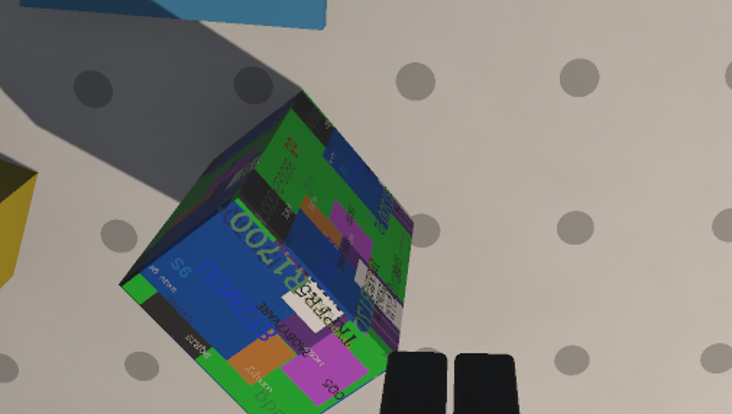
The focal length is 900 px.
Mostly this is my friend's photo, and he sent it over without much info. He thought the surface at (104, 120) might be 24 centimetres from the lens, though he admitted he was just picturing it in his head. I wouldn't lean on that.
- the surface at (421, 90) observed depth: 30.1 centimetres
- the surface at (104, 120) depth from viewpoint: 31.6 centimetres
